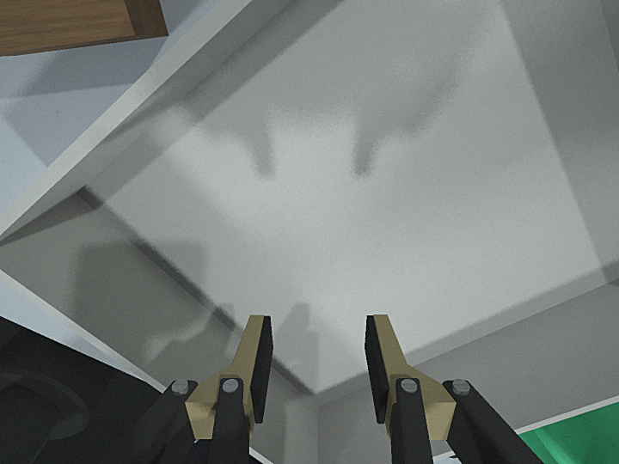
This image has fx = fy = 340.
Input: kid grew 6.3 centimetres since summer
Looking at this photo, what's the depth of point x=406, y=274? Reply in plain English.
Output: The range from the camera to point x=406, y=274 is 21.8 centimetres.
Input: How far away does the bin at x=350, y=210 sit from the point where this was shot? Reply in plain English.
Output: Measured from the camera, the bin at x=350, y=210 is 19.6 centimetres away.
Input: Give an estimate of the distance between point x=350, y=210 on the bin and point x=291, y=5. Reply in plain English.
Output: The straight-line distance between point x=350, y=210 on the bin and point x=291, y=5 is 10.4 centimetres.
